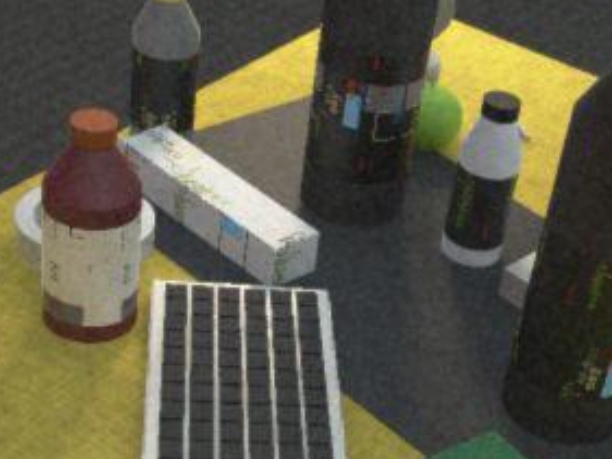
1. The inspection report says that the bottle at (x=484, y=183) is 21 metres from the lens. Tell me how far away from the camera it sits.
21 metres can't be right. It looks like about 1.082 metres.
